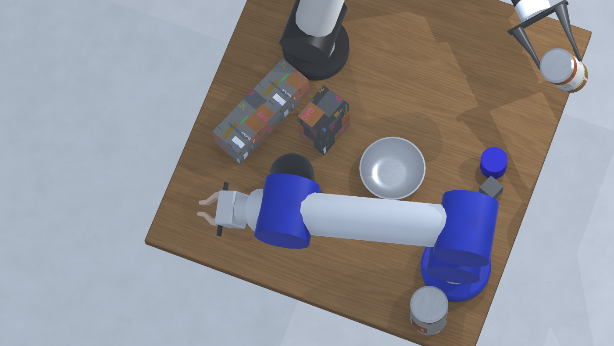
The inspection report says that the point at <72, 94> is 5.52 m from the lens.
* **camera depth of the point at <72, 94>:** 5.52 m.
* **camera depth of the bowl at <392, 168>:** 4.41 m.
